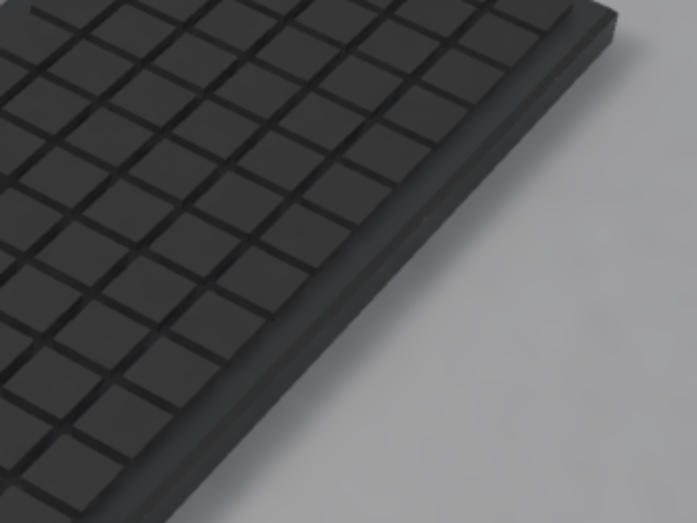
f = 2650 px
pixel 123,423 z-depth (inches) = 22.8
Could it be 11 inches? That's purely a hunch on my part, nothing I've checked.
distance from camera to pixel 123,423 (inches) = 22.8
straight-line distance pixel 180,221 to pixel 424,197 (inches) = 2.4
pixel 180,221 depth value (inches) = 24.7
